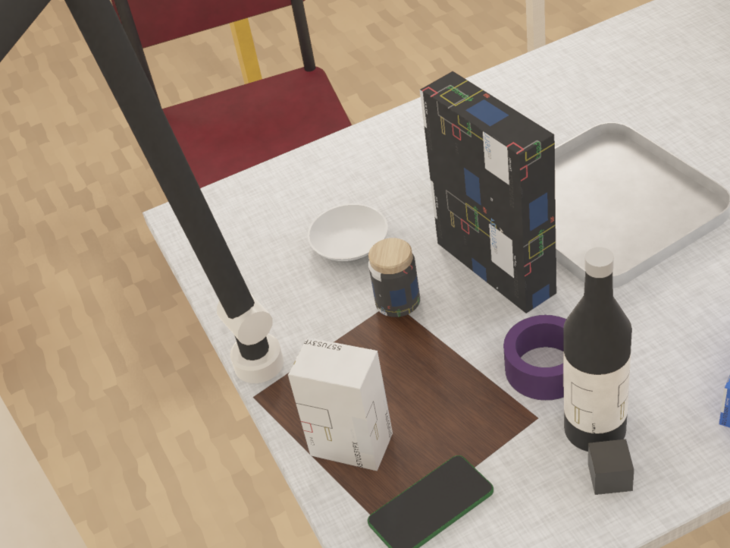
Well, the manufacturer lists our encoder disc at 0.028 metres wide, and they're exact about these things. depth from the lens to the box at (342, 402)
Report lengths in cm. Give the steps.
True size ≈ 10.8 cm
Edges: (299, 412), (385, 396)
Size in pixels = √((385 - 299)² + (412 - 396)²) = 87 px
Focal length ≈ 1120 px
Depth = focal length · true size / size in pixels = 1120 · 10.8 / 87 = 139.0 cm
